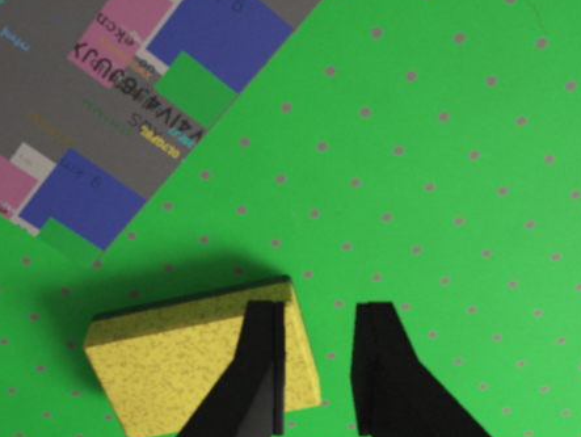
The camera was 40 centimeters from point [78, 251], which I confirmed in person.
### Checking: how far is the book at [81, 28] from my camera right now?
about 33.3 centimeters

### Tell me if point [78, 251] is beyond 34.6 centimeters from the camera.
yep

